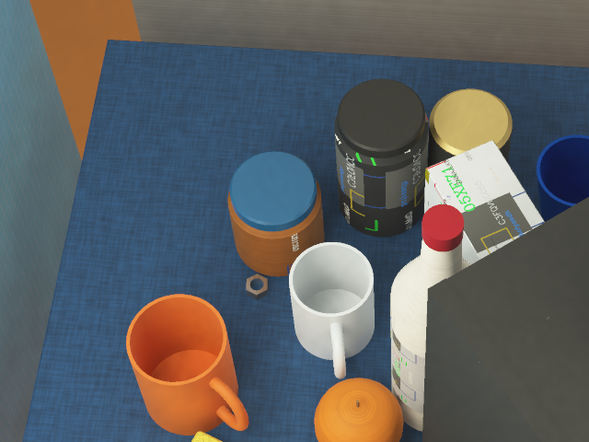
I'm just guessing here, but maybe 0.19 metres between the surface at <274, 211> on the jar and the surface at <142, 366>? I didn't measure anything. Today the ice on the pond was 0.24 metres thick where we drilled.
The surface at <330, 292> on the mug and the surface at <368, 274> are 0.082 metres apart.
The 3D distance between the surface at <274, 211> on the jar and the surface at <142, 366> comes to 0.178 metres.
